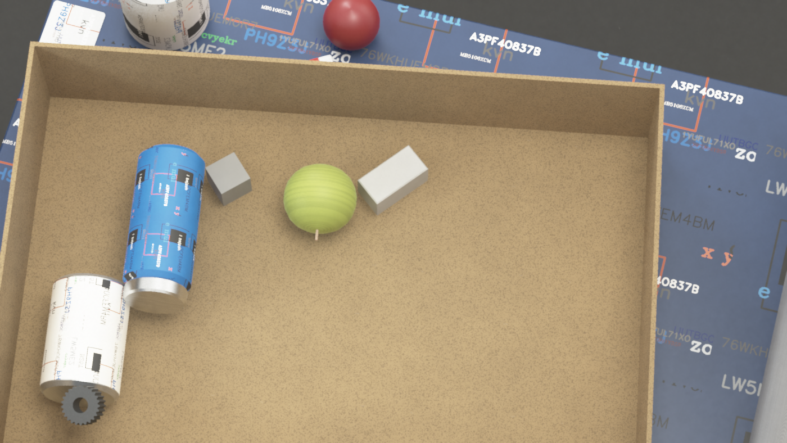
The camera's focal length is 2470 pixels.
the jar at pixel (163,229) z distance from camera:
2.3 m.
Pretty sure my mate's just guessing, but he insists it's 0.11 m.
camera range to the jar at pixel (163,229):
2.3 m.
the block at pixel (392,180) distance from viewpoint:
2.38 m.
